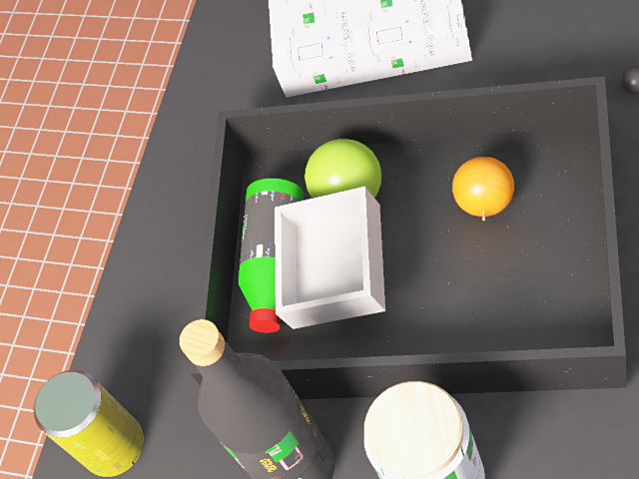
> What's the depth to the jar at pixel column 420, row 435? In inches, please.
~39.4 in
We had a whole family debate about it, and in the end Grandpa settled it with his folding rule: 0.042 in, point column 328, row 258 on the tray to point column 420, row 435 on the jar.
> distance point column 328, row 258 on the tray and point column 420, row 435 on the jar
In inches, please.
It looks closer to 10.1 in, so I'd double-check that 0.042 in.
